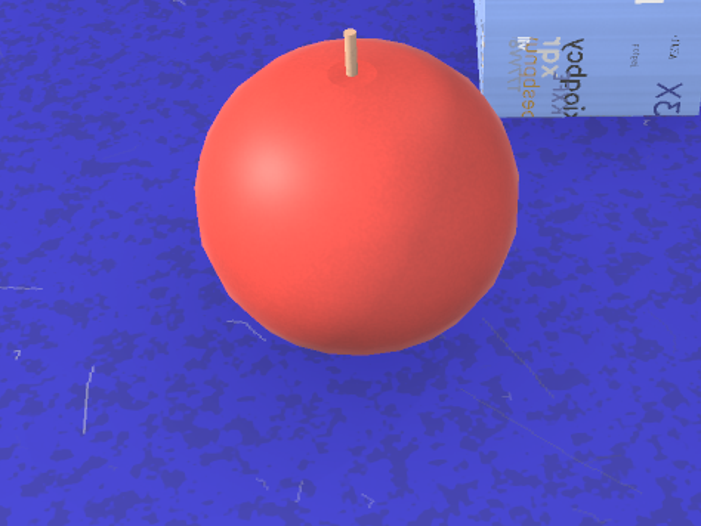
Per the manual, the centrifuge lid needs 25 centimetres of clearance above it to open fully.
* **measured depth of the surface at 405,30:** 42.5 centimetres
